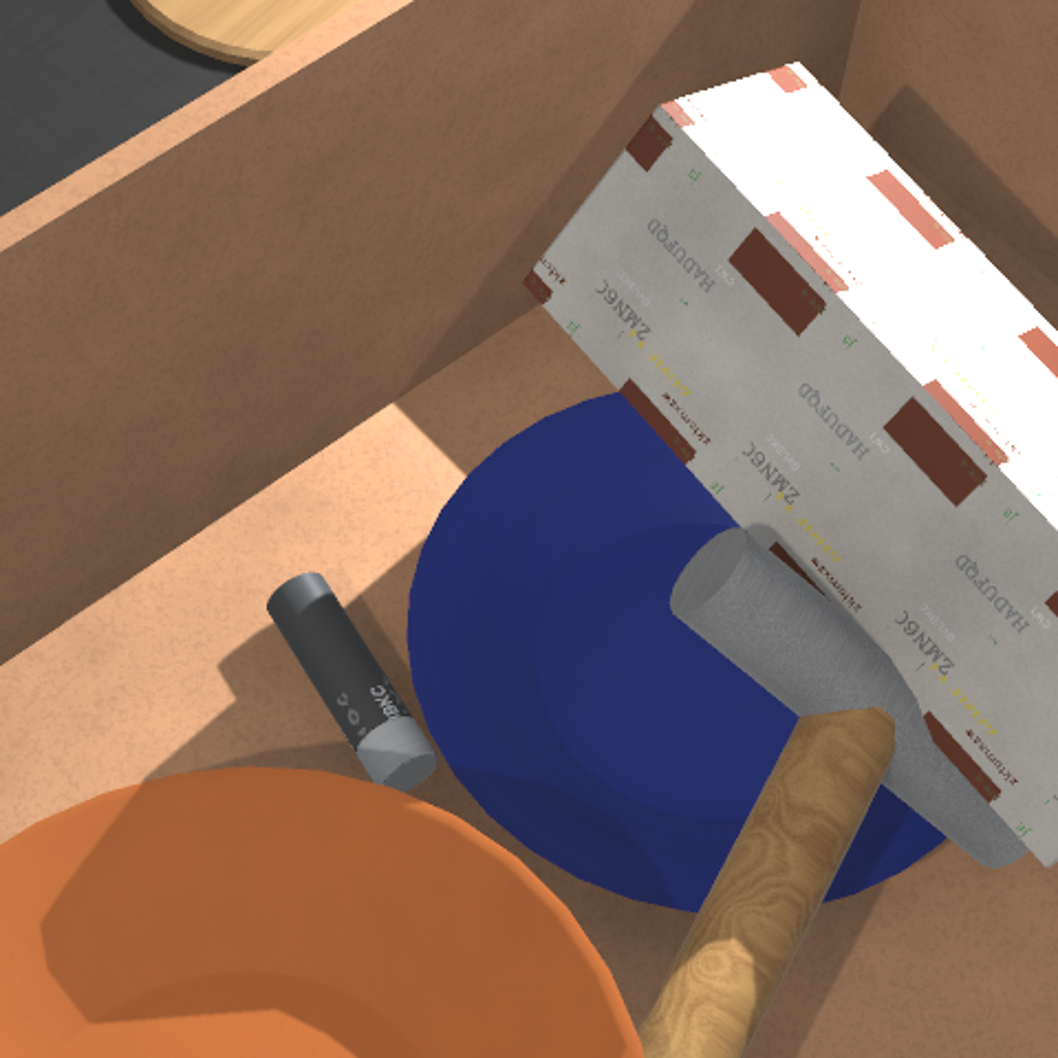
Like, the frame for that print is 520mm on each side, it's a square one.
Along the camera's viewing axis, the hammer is 665mm out.
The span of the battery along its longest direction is 67mm.
